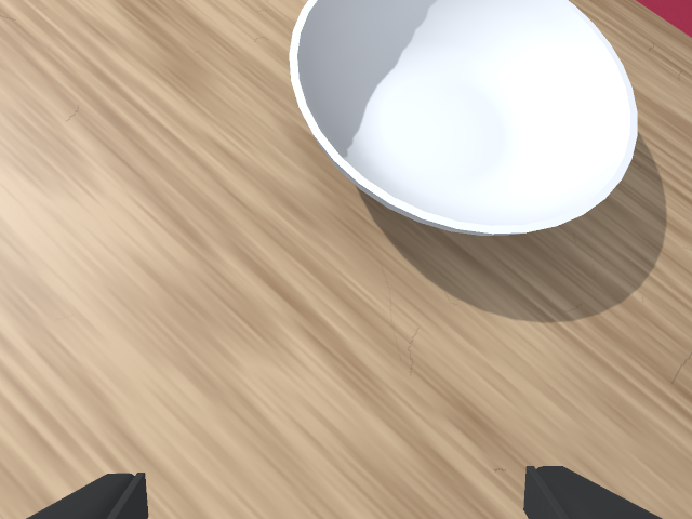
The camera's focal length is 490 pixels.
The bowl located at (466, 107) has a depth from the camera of 9 inches.
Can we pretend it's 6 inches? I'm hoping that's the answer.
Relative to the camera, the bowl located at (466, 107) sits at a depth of 9 inches.
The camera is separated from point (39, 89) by 8 inches.
